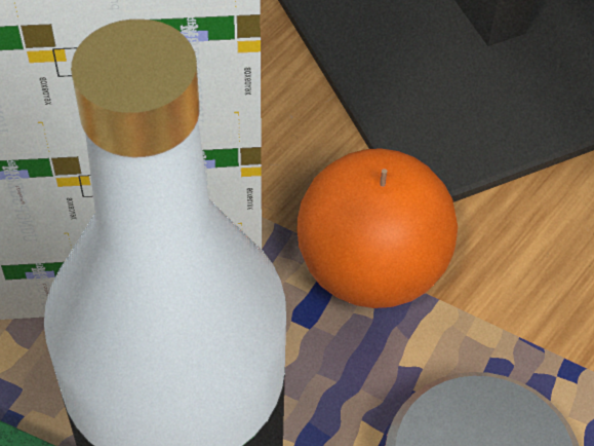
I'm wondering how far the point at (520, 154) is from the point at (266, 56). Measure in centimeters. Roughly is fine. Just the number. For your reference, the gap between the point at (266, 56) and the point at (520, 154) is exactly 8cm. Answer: 8
